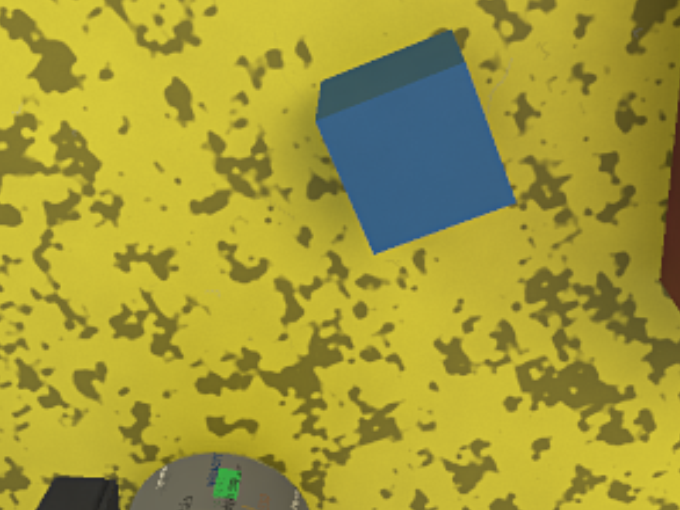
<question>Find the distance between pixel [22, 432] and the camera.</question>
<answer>270 mm</answer>
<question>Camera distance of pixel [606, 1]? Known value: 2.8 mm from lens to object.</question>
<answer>2.8 mm can't be right. It looks like about 217 mm.</answer>
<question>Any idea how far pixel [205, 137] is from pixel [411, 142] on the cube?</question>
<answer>59 mm</answer>
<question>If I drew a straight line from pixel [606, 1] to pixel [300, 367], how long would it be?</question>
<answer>122 mm</answer>
